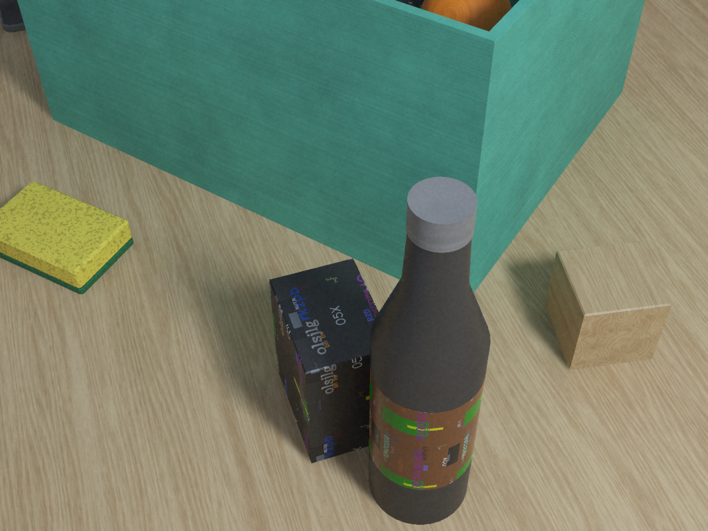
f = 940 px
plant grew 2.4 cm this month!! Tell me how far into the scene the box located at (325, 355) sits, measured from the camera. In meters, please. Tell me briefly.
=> The range from the camera to the box located at (325, 355) is 0.521 m.
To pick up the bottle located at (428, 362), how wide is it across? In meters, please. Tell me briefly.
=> Edge to edge, the bottle located at (428, 362) spans 0.057 m.
